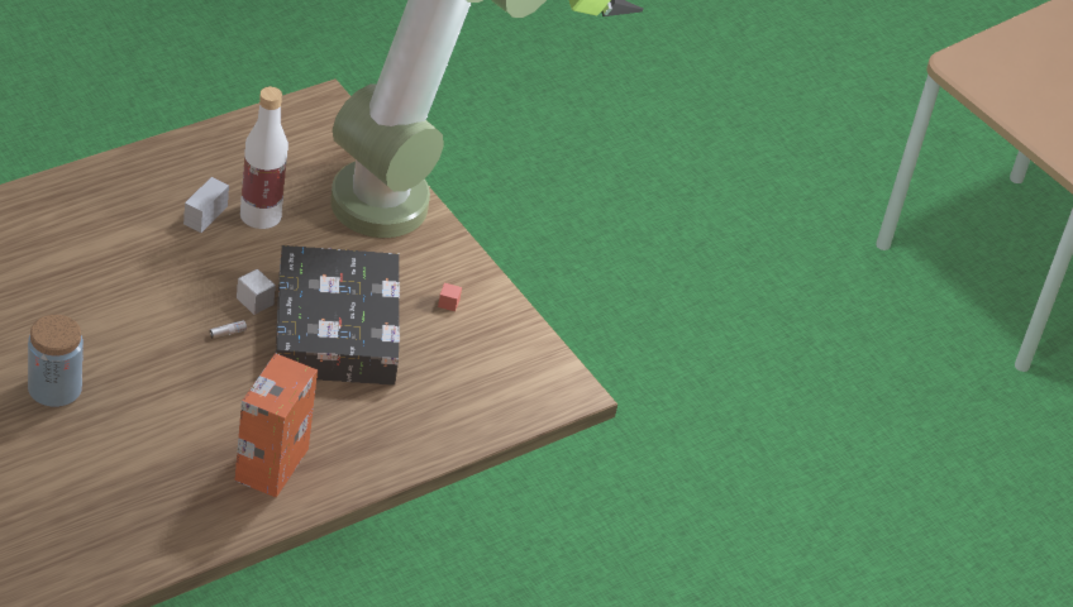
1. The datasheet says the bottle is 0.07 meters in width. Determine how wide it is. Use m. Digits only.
0.07
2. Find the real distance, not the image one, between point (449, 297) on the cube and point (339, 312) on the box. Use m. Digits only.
0.21
